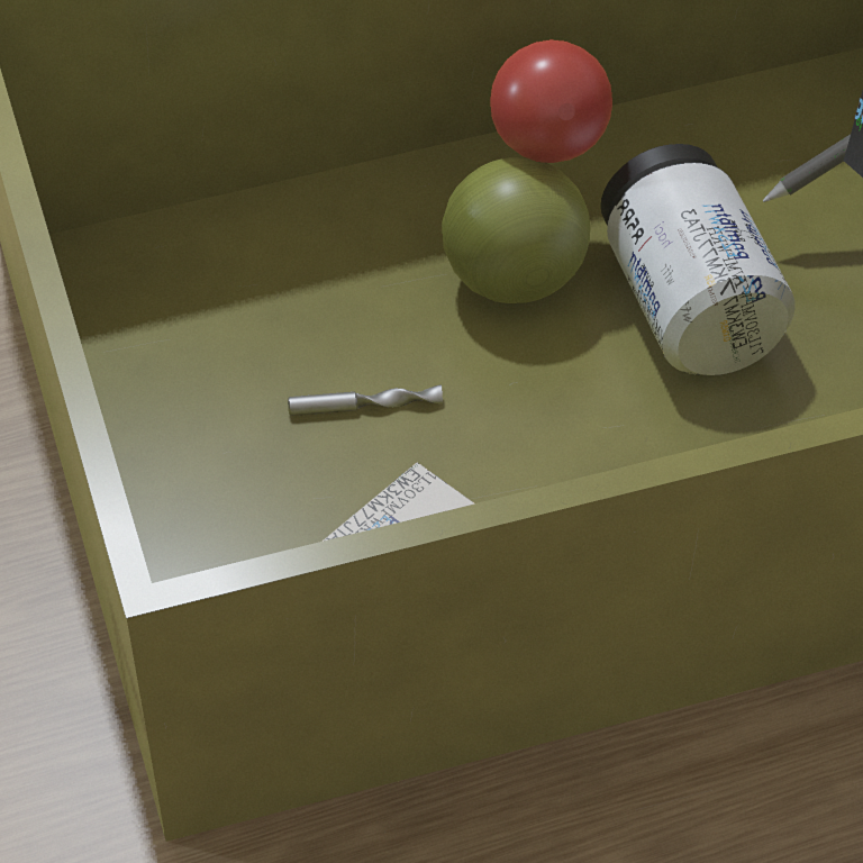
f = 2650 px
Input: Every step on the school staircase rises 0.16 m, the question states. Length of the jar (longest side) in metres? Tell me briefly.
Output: Around 0.12 m long.
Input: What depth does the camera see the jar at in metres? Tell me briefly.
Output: 1.3 m, roughly.
